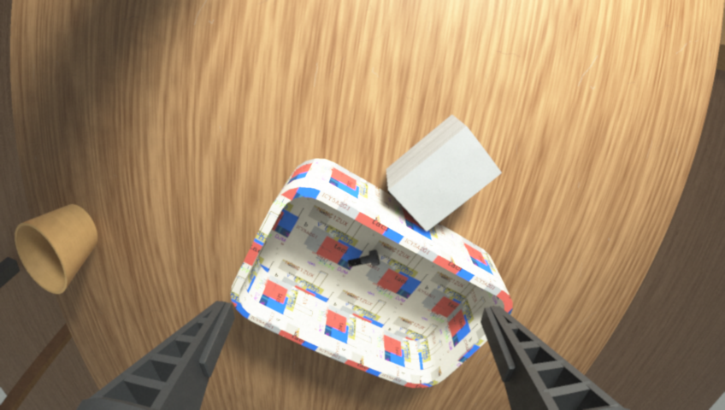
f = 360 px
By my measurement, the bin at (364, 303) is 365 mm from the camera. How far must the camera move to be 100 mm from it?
265 mm.
